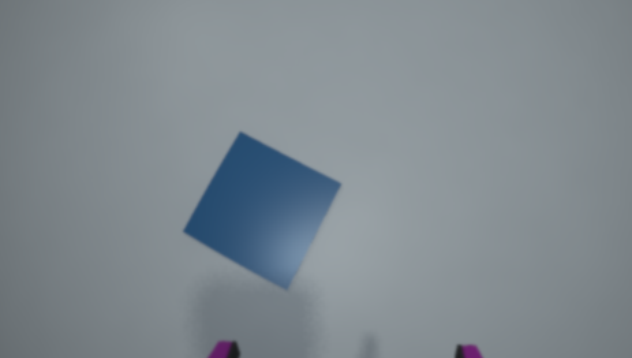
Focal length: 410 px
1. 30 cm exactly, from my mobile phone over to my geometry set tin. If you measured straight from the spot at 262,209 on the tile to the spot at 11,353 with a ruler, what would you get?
Approximately 19.1 cm.
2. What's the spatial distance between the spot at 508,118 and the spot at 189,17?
Approximately 21.5 cm.
